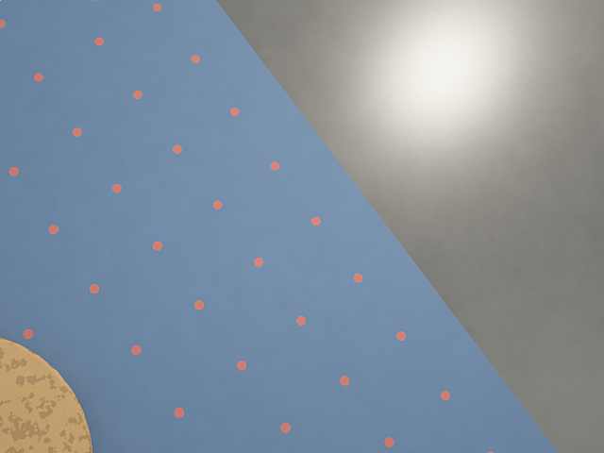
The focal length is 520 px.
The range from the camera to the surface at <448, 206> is 96.2 centimeters.
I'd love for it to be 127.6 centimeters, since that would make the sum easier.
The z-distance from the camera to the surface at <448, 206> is 96.2 centimeters.
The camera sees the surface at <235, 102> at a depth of 21.2 centimeters.
